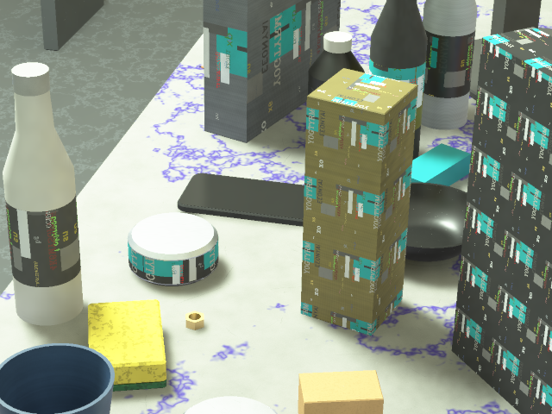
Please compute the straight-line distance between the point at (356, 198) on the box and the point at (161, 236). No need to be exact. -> ~22 cm
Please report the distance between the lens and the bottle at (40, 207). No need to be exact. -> ~110 cm
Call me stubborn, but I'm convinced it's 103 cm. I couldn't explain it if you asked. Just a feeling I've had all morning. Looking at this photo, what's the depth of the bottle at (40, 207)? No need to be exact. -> ~110 cm
